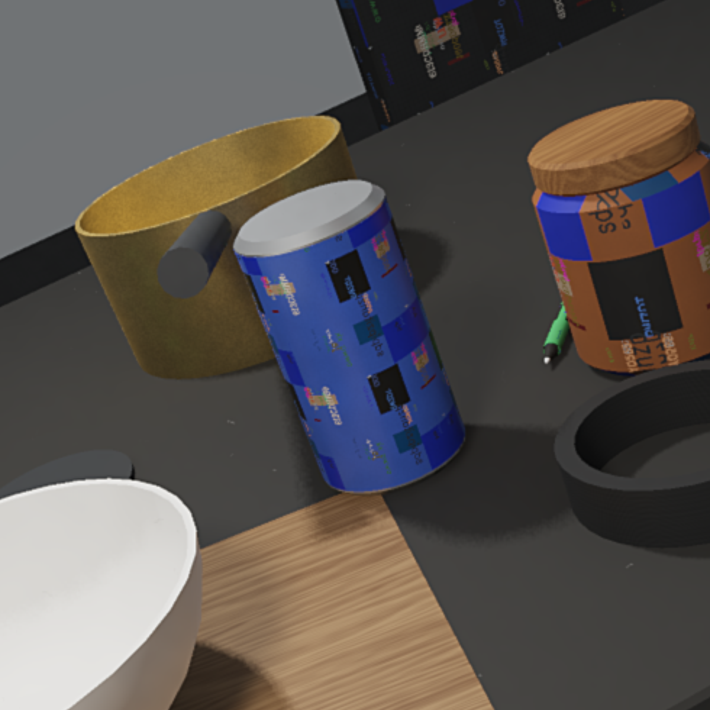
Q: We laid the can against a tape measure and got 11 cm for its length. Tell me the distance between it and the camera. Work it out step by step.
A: Actual span ≈ 11.0 cm (from the question)
Edge pixels: (299, 192), (401, 488)
Span in pixels = √((401 − 299)² + (488 − 192)²) = 313 px
Focal length ≈ 1330 px
Depth = focal length × actual span ÷ span in pixels = 1330 × 11.0 ÷ 313 = 46.7 cm
